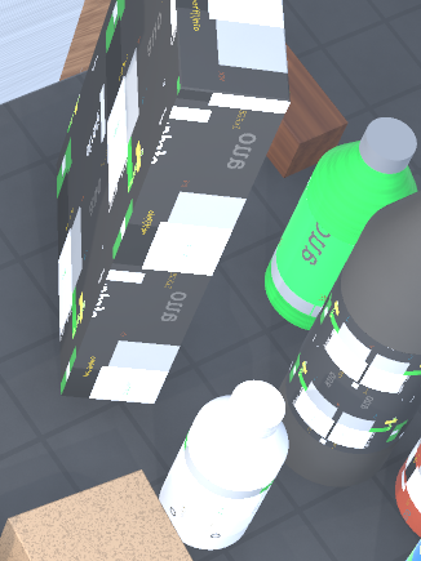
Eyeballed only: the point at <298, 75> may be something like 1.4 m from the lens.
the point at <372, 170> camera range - 1.39 m.
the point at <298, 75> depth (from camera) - 1.55 m.
